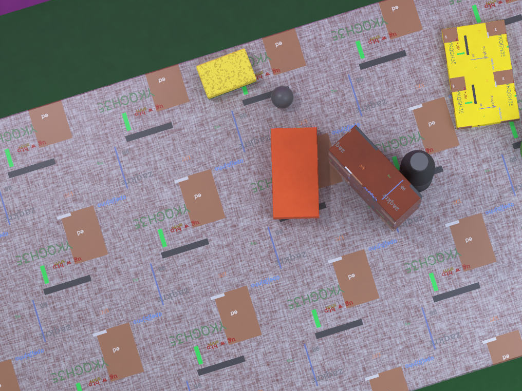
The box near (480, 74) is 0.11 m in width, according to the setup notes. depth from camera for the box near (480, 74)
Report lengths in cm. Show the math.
Physical size ~ 11.0 cm (given)
Edge pixels: (449, 79), (511, 69)
Size in the image = sqrt((511 - 449)**2 + (79 - 69)**2) = 63 px
Focal length ~ 2950 px
Depth = focal length * physical size / size in the image = 2950 * 11.0 / 63 = 515.1 cm
